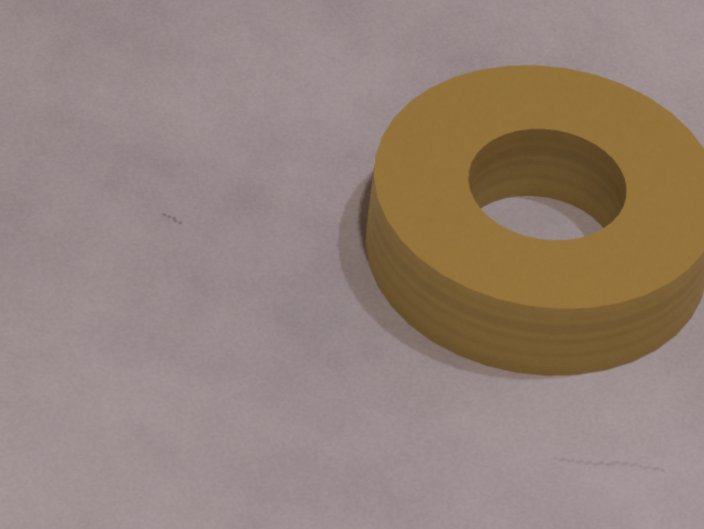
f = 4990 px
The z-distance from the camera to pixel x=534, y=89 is 102 centimeters.
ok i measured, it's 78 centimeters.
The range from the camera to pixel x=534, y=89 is 78 centimeters.
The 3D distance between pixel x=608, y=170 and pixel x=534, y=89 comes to 2 centimeters.
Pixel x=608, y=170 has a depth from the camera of 77 centimeters.
